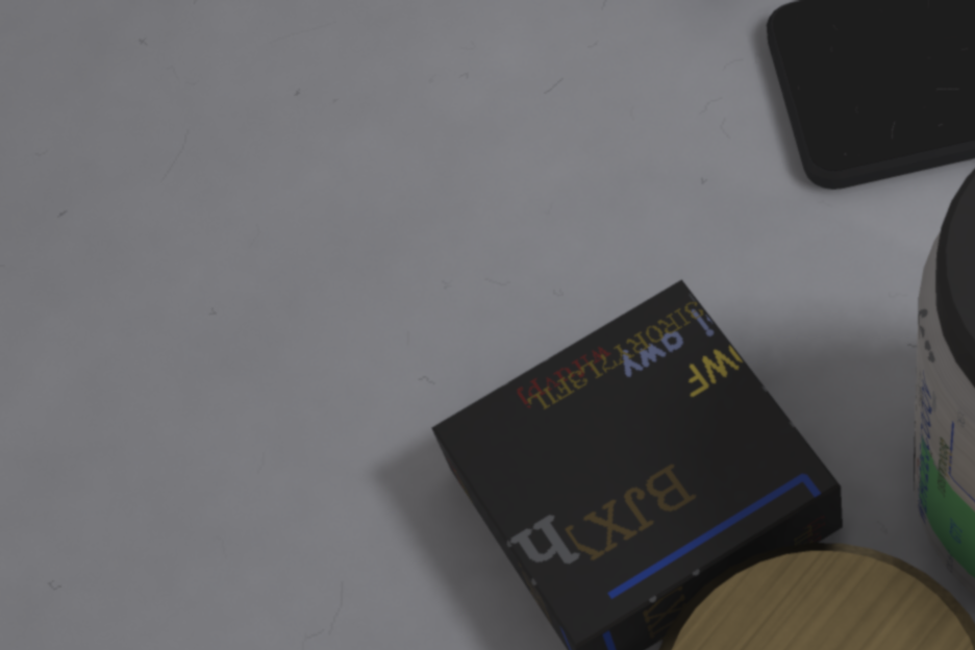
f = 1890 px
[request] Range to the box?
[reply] 494 millimeters
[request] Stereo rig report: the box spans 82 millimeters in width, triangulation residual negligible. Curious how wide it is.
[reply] 82 millimeters
